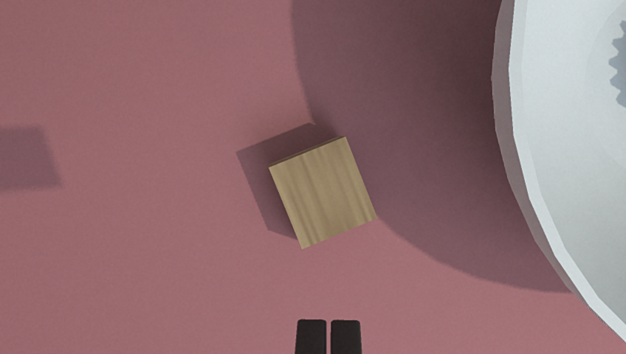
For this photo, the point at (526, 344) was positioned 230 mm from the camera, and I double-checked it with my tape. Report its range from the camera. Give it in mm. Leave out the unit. 230
